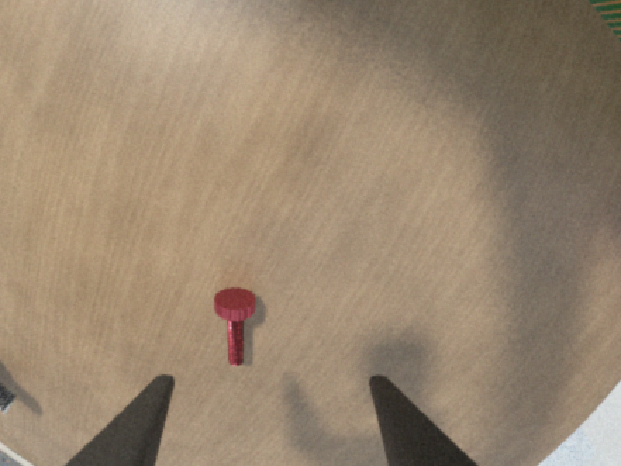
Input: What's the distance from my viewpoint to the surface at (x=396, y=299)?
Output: Roughly 0.22 metres.
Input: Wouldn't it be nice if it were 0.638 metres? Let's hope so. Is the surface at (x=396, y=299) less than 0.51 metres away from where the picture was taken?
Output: Yes.
